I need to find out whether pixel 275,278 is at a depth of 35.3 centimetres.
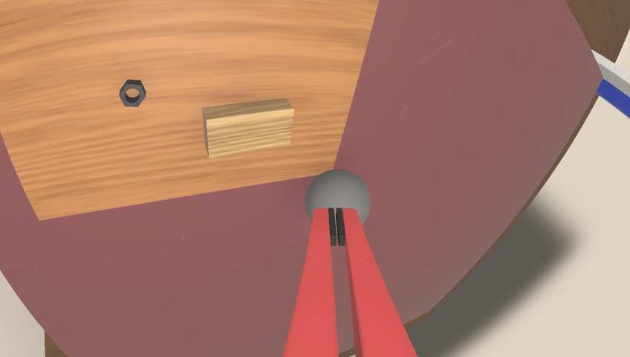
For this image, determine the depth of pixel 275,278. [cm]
41.9 centimetres
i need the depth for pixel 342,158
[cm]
31.9 centimetres
